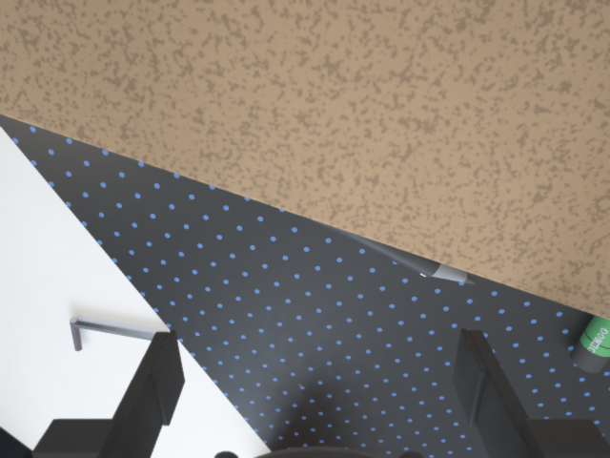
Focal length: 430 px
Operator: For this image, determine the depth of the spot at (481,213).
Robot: It's 9.3 centimetres away.
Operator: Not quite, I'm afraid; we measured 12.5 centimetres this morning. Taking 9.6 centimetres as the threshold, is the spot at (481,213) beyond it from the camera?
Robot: Yes
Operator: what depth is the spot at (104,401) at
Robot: The depth is 39.3 centimetres.
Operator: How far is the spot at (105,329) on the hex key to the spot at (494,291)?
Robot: Straight line: 28.8 centimetres.
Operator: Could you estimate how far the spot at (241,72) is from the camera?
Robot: It's 11.4 centimetres away.
